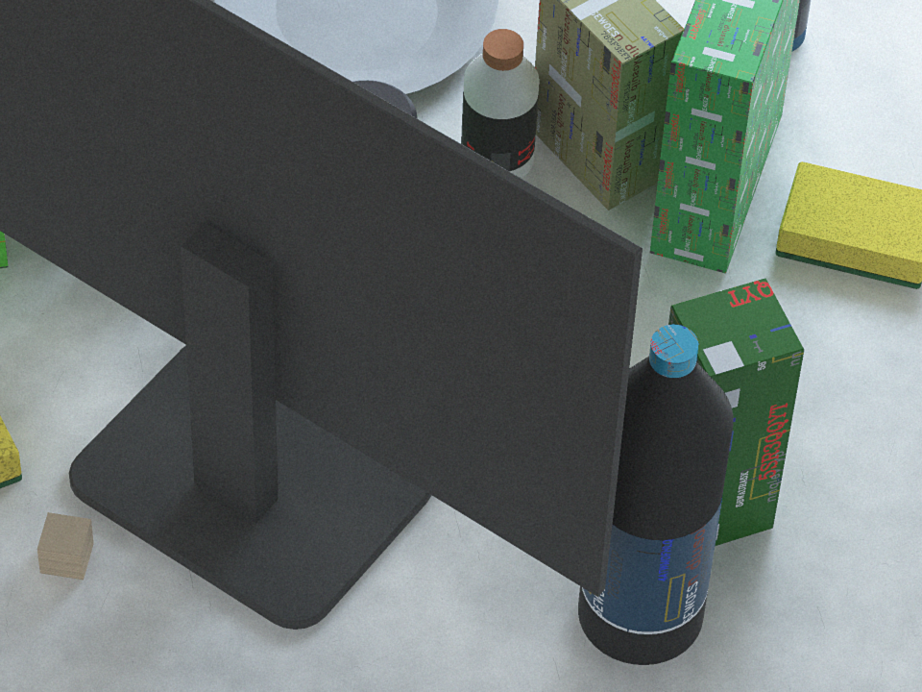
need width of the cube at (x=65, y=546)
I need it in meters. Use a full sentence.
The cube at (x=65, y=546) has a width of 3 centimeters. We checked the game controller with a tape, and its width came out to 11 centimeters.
Edge to edge, the cube at (x=65, y=546) spans 0.03m.
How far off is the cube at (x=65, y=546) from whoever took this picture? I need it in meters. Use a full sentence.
The distance from the camera to the cube at (x=65, y=546) is 2.02m.
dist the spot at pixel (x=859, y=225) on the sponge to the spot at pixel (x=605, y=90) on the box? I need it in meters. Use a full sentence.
The Euclidean distance from the spot at pixel (x=859, y=225) on the sponge to the spot at pixel (x=605, y=90) on the box measures 0.18m.
